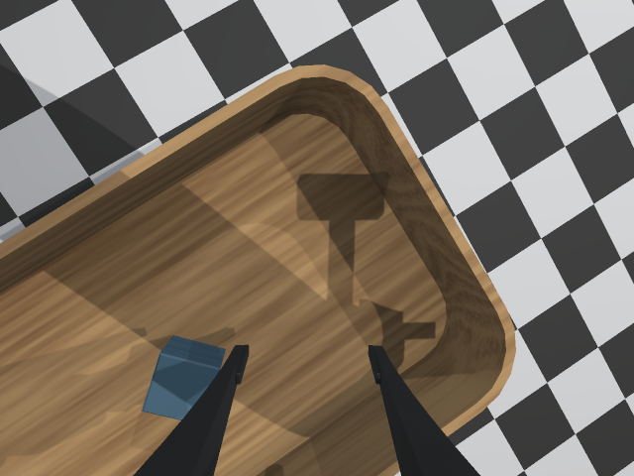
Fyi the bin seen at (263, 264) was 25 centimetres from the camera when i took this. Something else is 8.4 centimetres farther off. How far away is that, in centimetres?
33.4

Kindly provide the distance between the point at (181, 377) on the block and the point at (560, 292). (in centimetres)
25.8

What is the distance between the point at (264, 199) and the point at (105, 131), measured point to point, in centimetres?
10.2

